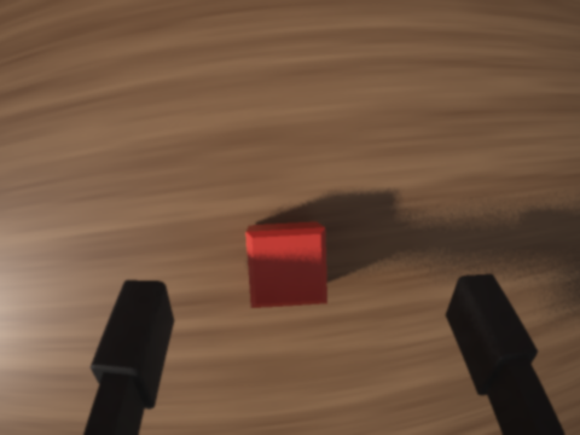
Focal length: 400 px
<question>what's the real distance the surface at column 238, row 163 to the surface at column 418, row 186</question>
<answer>2 inches</answer>
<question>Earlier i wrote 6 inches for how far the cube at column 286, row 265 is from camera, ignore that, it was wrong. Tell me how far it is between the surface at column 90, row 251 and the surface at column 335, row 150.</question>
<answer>3 inches</answer>
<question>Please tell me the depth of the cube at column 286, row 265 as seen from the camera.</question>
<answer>4 inches</answer>
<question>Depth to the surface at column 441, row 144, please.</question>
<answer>5 inches</answer>
